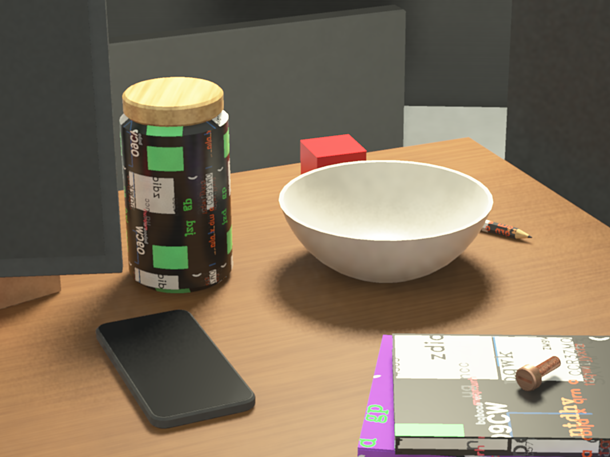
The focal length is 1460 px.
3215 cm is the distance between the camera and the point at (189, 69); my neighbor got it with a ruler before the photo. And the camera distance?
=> It looks closer to 3215 millimeters, so I'd double-check that 3215 cm.
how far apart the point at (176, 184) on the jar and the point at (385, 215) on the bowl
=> 202 millimeters
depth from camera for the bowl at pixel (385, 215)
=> 1161 millimeters
